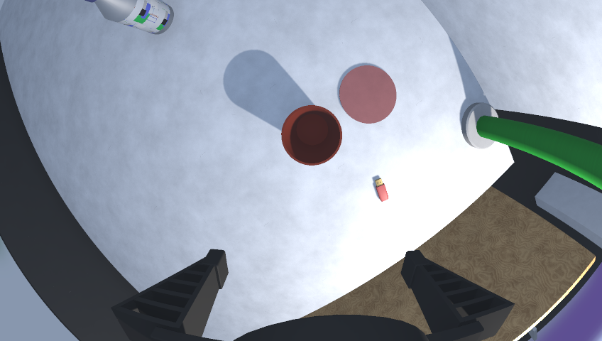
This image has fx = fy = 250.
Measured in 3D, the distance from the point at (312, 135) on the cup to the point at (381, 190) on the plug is 159 mm.
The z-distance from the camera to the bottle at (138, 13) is 274 mm.
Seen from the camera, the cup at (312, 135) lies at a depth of 412 mm.
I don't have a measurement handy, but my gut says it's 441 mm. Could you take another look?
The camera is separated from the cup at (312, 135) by 412 mm.
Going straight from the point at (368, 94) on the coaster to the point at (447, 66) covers 169 mm.
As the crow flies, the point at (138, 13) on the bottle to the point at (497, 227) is 911 mm.
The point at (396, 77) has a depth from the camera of 379 mm.
